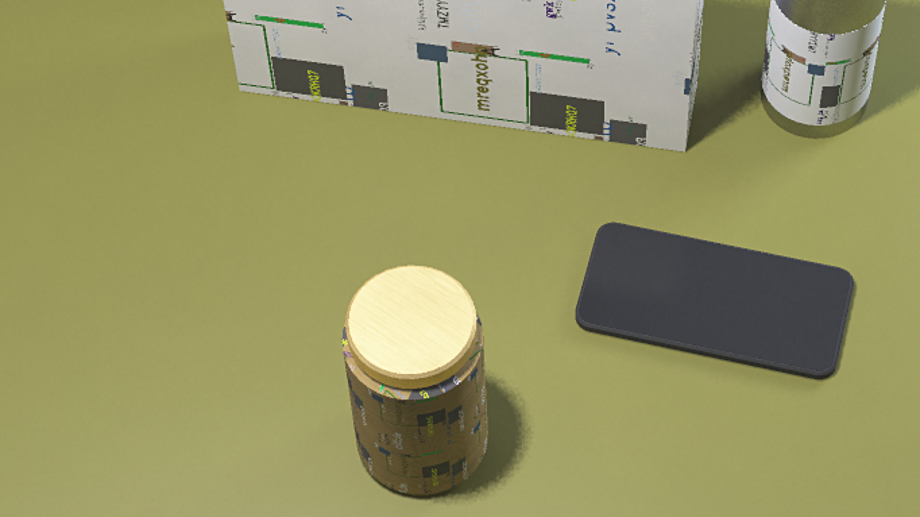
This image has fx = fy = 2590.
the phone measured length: 16 centimetres
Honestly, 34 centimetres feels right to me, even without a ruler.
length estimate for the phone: 16 centimetres
